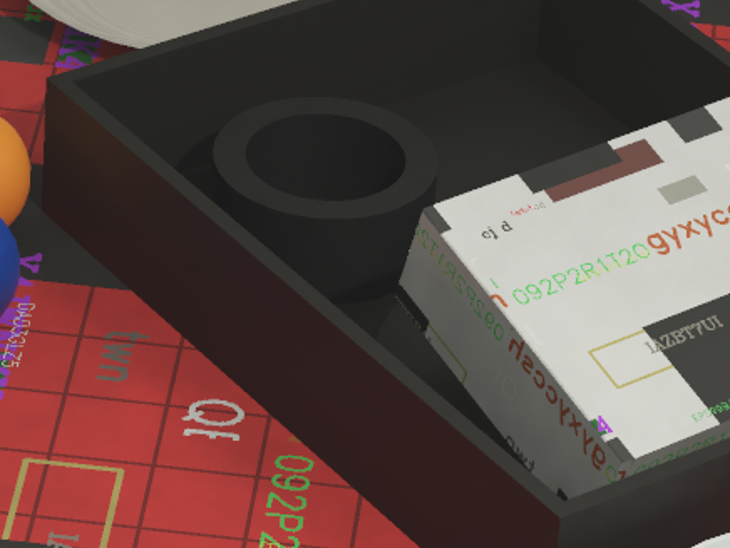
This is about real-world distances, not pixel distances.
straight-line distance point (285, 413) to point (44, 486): 12 cm
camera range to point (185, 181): 227 cm
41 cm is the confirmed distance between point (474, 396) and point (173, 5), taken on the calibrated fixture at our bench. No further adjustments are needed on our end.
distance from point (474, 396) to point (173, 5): 41 cm
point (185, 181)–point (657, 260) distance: 23 cm
